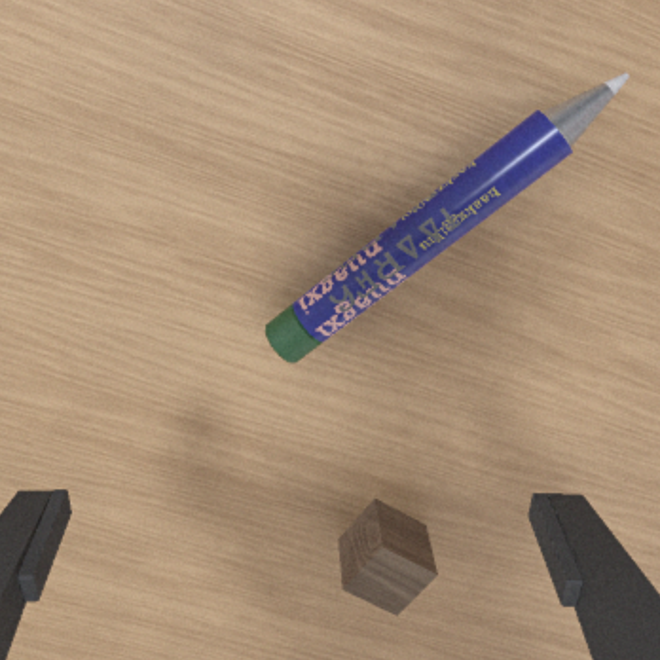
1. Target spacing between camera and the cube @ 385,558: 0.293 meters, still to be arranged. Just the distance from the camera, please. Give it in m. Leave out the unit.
0.281
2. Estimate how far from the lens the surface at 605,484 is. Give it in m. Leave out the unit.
0.303
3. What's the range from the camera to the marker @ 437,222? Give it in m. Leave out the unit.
0.226
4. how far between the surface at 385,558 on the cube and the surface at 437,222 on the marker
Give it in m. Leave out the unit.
0.132
